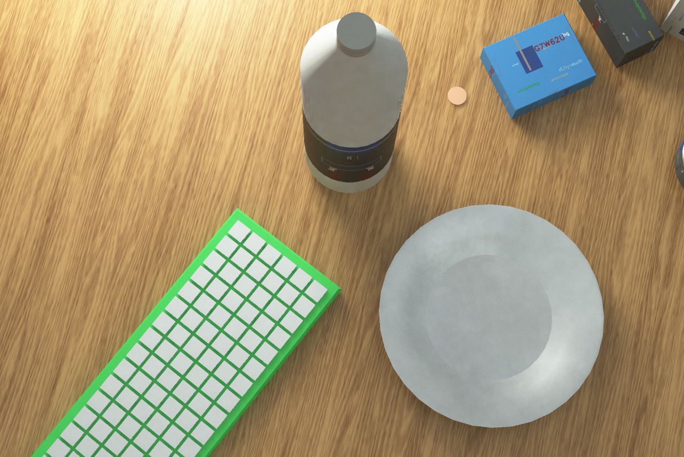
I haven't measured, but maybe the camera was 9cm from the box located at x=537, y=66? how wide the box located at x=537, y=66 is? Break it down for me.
Depth ≈ 120.5 cm
Opposite edges: (493, 85), (581, 46)
Apparent size = √((581 - 493)² + (85 - 46)²) = 96 px
Focal length ≈ 1200 px
Physical size = depth × apparent size / focal length = 120.5 × 96 / 1200 = 9.6 cm
